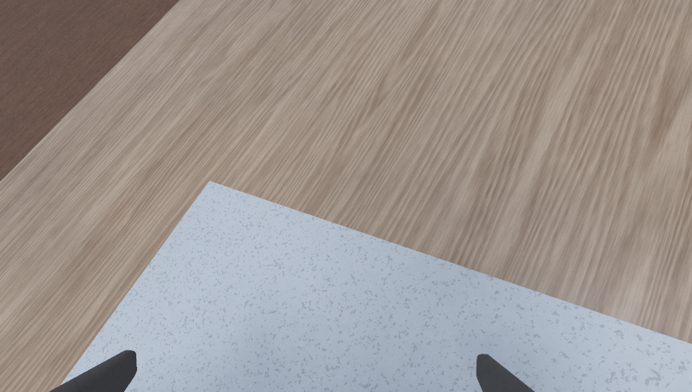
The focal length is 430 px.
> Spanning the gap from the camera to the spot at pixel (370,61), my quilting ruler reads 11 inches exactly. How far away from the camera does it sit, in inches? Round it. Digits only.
11
